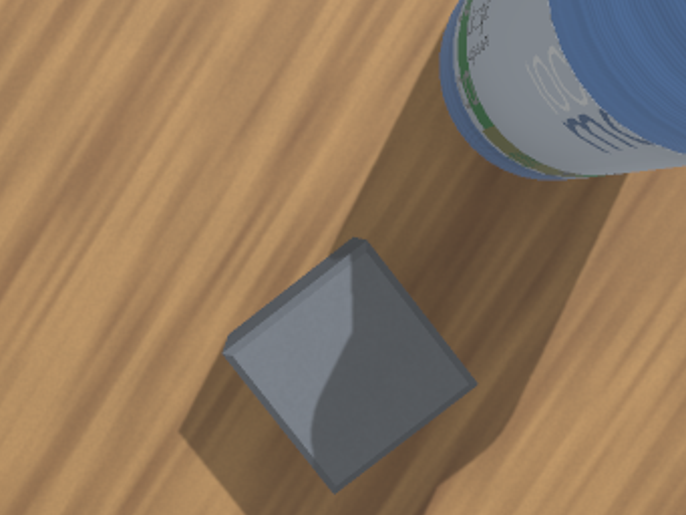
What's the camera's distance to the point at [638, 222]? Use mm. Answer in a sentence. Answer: Measured from the camera, the point at [638, 222] is 200 mm away.
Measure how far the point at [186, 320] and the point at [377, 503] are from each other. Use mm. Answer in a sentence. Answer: From the point at [186, 320] to the point at [377, 503] it is 52 mm.
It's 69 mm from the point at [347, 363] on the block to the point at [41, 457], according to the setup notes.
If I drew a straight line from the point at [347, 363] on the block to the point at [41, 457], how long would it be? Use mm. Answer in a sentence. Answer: A string stretched from the point at [347, 363] on the block to the point at [41, 457] would measure 69 mm.
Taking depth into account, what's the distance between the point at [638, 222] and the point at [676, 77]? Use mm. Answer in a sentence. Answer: A string stretched from the point at [638, 222] to the point at [676, 77] would measure 99 mm.
